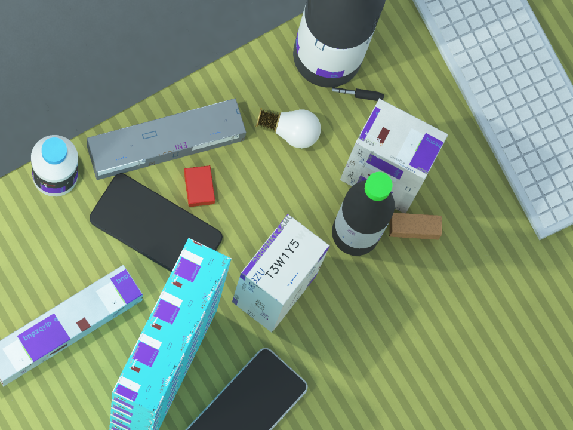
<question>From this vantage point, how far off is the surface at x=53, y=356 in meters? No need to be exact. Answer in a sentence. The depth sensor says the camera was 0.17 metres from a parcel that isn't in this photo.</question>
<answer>That's 2.8 metres.</answer>
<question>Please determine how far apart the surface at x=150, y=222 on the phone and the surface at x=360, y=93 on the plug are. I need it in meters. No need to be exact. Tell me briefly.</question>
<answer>roughly 0.3 metres</answer>
